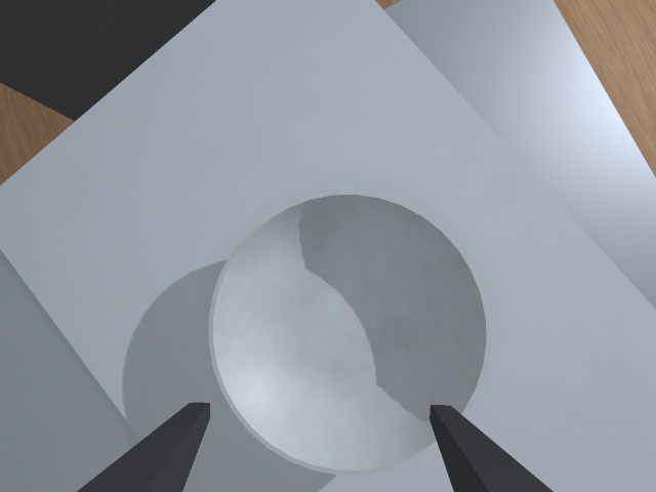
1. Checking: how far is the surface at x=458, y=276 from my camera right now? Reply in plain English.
The distance from the camera to the surface at x=458, y=276 is 23.8 cm.
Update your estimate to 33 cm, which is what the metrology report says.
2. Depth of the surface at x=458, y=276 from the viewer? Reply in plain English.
Relative to the camera, the surface at x=458, y=276 sits at a depth of 33 cm.
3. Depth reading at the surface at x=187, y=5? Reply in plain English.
The range from the camera to the surface at x=187, y=5 is 80.4 cm.
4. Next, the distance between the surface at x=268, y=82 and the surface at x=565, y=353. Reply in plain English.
Between the surface at x=268, y=82 and the surface at x=565, y=353, the distance is 40.1 cm.
